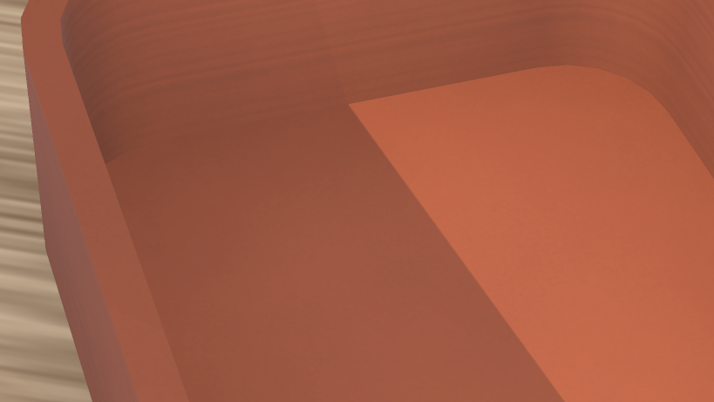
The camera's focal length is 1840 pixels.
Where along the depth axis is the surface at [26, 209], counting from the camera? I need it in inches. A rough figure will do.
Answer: 13 in
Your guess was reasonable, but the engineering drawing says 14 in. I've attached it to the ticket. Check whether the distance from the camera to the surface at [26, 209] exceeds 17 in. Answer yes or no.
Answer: no
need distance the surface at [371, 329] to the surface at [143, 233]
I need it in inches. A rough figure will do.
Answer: 2 in
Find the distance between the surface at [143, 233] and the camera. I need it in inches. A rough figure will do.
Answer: 14 in
